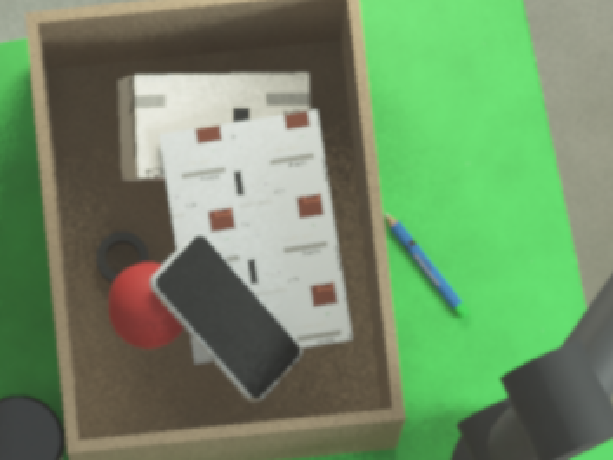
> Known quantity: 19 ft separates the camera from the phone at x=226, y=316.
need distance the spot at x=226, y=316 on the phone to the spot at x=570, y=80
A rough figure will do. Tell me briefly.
I get 5 ft.
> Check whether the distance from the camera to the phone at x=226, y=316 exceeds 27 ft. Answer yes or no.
No
